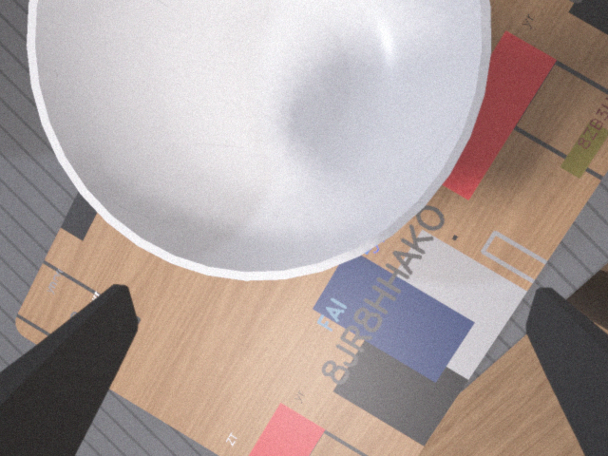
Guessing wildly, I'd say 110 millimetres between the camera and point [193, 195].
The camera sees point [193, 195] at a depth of 174 millimetres.
